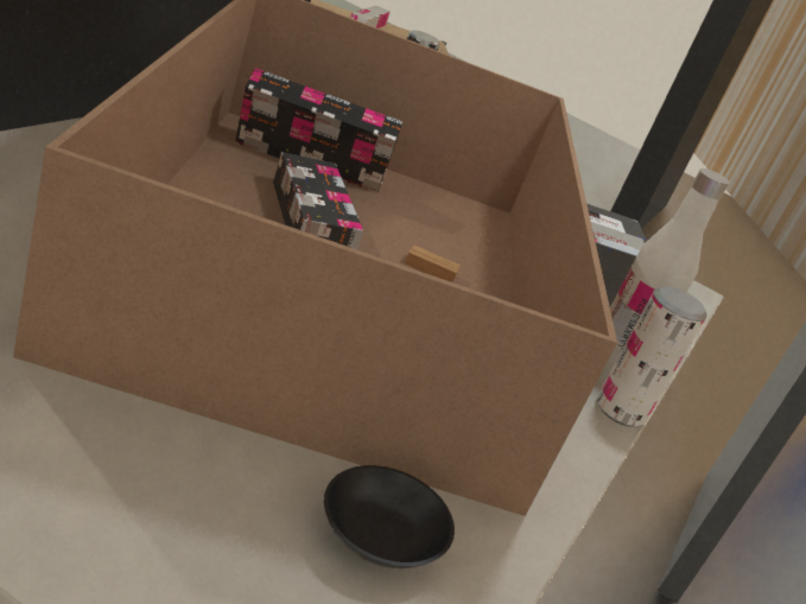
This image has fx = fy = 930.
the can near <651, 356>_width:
0.05m
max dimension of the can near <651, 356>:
0.14m
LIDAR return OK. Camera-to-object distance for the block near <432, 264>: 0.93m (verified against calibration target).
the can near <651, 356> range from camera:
0.791m
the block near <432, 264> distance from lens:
0.93m
